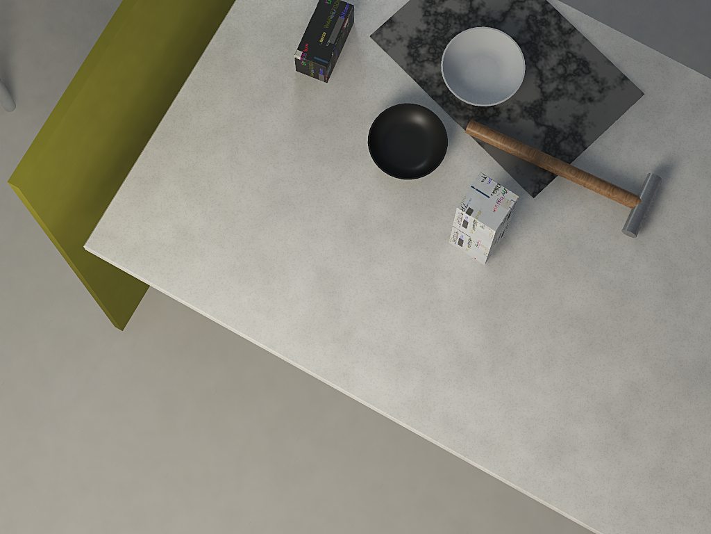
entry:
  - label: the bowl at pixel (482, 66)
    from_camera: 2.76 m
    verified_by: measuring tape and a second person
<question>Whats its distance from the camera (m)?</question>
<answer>Depth: 2.76 m.</answer>
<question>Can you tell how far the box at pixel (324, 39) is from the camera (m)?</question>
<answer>The camera is 2.7 m from the box at pixel (324, 39).</answer>
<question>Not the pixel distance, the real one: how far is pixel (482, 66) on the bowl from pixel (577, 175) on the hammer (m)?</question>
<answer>0.26 m</answer>
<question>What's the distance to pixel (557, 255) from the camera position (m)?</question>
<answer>The depth is 2.69 m.</answer>
